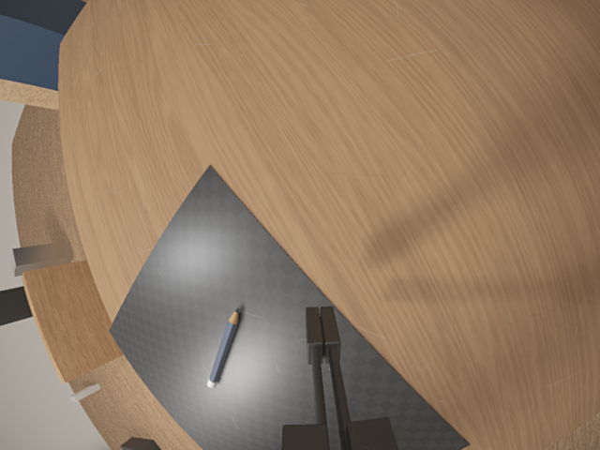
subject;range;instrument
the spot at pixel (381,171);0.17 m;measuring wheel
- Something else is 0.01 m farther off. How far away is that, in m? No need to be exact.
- 0.18 m
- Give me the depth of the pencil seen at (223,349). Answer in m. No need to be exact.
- 0.21 m
